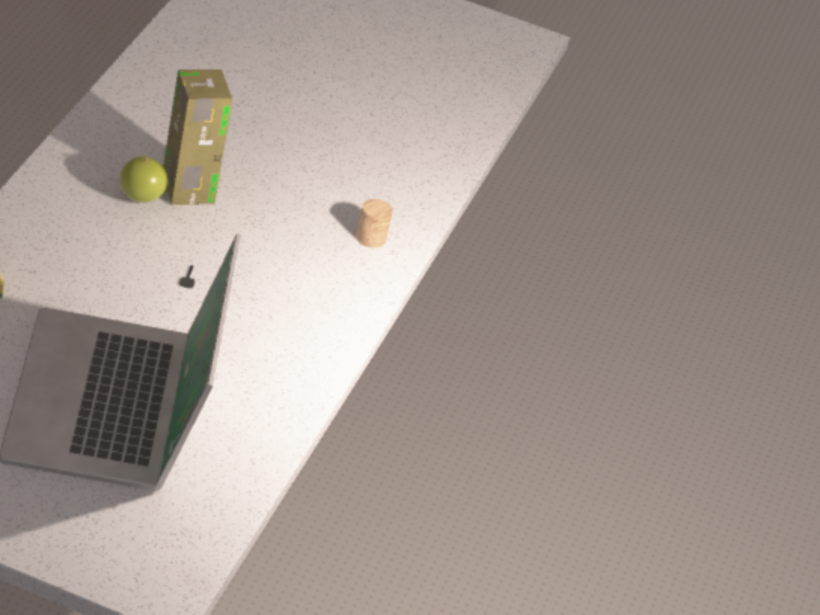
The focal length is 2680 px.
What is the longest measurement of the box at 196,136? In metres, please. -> About 0.22 m.
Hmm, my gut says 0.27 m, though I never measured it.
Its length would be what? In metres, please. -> Maybe 0.22 m.
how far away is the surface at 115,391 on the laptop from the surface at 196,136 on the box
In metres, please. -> The distance is about 0.49 m.
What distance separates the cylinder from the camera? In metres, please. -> Somewhere near 4.16 m.
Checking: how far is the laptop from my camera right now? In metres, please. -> I'd estimate 3.81 m.
